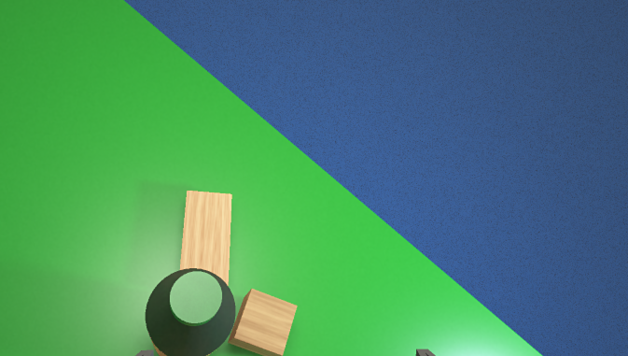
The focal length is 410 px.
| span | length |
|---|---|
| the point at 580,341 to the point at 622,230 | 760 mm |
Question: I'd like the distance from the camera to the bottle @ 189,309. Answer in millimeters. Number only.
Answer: 282

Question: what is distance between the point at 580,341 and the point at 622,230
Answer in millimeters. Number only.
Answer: 760

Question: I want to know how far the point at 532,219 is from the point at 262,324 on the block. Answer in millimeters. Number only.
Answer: 2022

